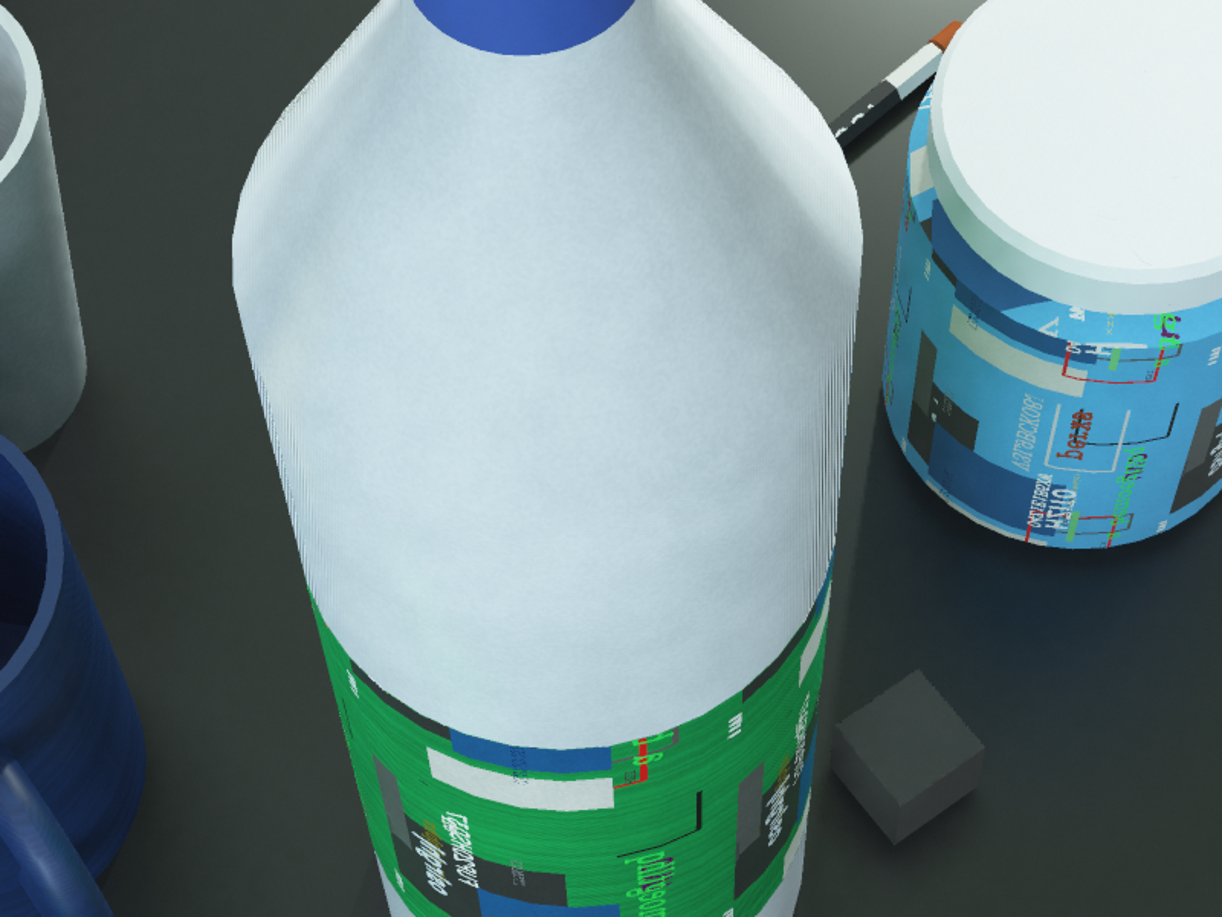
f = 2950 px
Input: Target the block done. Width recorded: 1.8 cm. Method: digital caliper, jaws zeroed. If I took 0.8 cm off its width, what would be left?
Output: That would be 1 cm.
